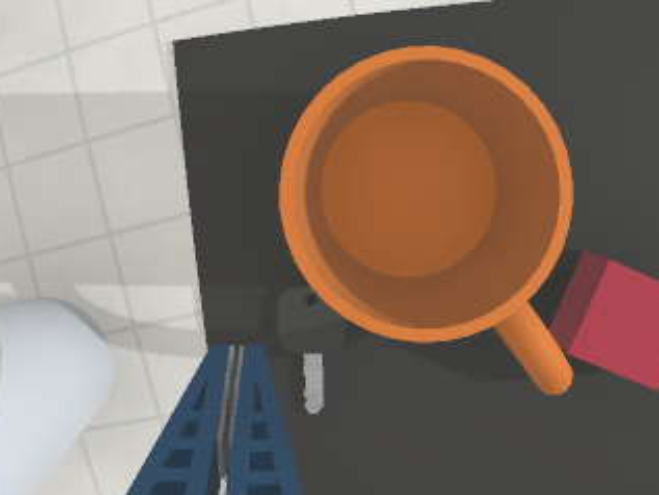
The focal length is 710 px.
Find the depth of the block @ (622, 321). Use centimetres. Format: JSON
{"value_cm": 21.3}

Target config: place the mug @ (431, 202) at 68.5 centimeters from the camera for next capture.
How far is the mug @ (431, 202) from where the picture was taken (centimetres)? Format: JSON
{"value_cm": 23.8}

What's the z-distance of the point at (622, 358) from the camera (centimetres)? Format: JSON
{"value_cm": 21.5}

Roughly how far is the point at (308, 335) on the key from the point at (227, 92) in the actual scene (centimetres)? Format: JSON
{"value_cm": 8.9}

